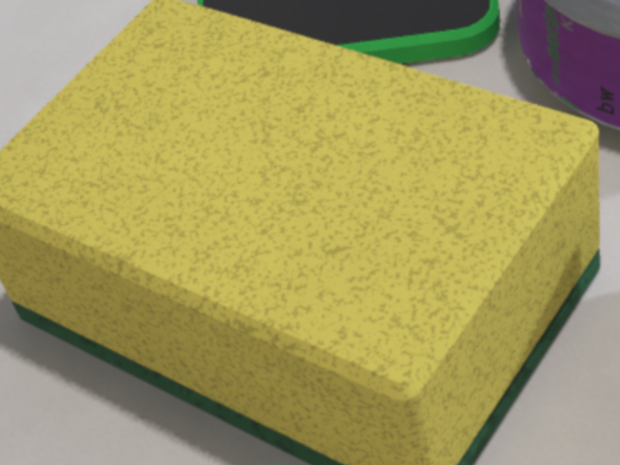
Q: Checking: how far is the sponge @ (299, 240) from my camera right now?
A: 23.5 centimeters.
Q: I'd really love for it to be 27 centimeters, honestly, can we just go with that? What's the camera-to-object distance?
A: 23.5 centimeters.
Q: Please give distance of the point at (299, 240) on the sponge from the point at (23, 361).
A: 7.9 centimeters.
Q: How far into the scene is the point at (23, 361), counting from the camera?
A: 28 centimeters.
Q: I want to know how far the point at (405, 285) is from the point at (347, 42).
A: 11.1 centimeters.
